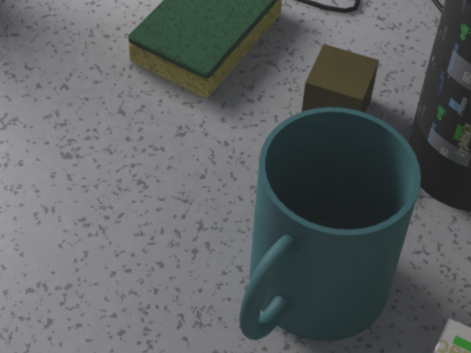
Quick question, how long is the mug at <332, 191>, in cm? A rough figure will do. around 13 centimetres
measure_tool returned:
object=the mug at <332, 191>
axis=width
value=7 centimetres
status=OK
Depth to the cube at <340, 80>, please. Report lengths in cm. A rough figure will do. around 57 centimetres
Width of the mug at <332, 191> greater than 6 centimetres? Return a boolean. true
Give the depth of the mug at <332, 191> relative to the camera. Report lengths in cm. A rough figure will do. around 52 centimetres
